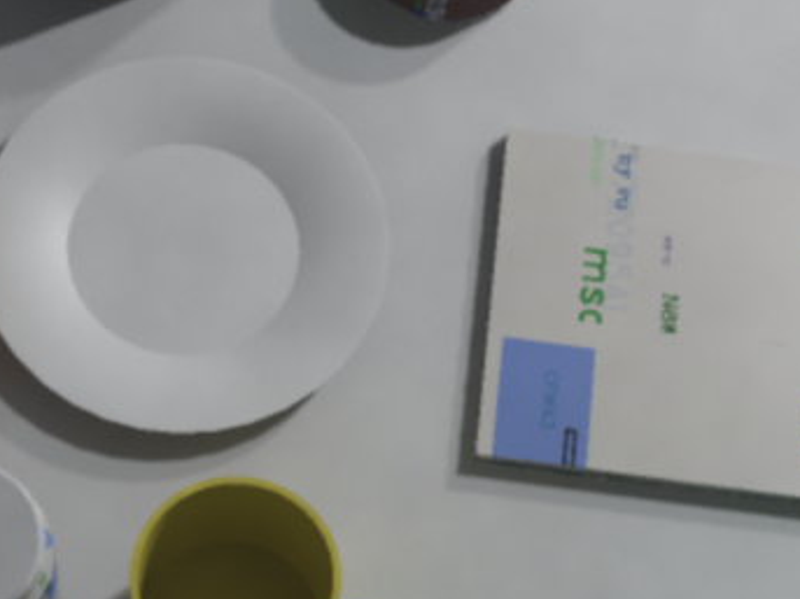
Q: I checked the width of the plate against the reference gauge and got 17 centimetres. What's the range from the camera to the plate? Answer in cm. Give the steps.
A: Actual size ≈ 17.0 cm (from the question)
Opposite edges: (44, 105), (321, 382)
Size in pixels = sqrt((321 - 44)^2 + (382 - 105)^2) = 392 px
Focal length ≈ 2330 px
Distance = focal length * actual size / size in pixels = 2330 * 17.0 / 392 = 101.0 cm
